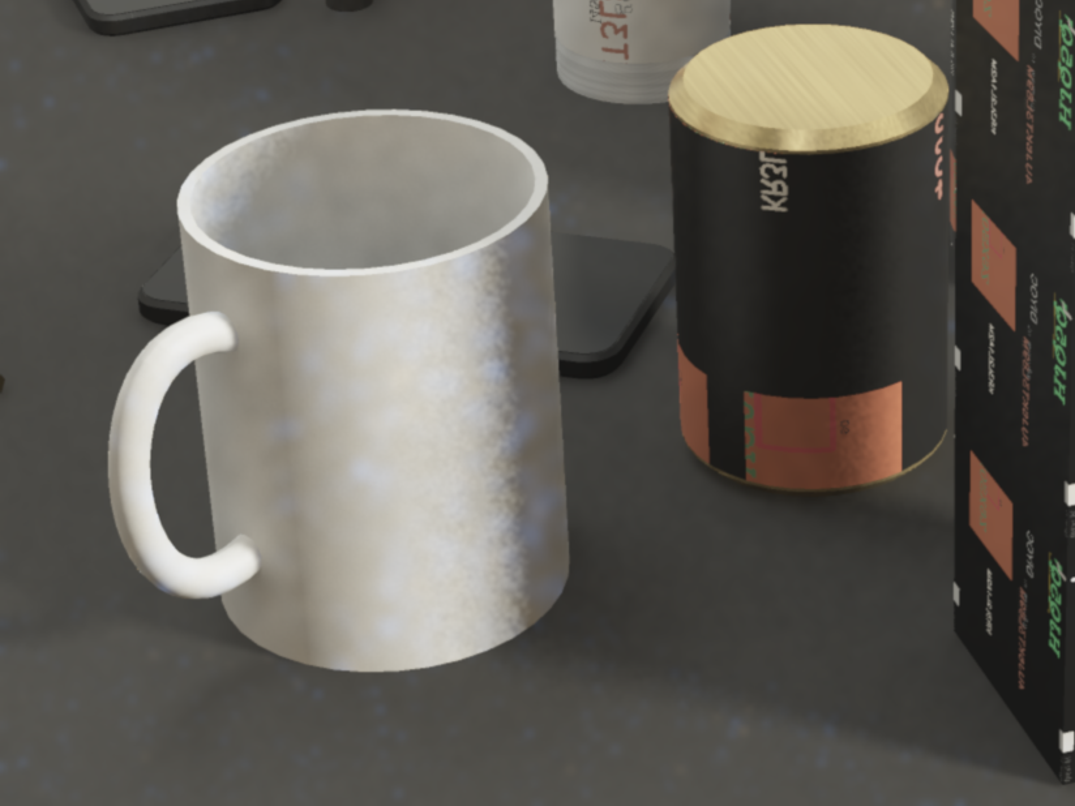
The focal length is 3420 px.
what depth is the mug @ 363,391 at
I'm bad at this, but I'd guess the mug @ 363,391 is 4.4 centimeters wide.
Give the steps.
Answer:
Physical size ~ 11.3 cm
Edges: (116, 406), (559, 380)
Size in the image = sqrt((559 - 116)**2 + (406 - 380)**2) = 444 px
Depth = focal length * physical size / size in the image = 3420 * 11.3 / 444 = 87.0 cm
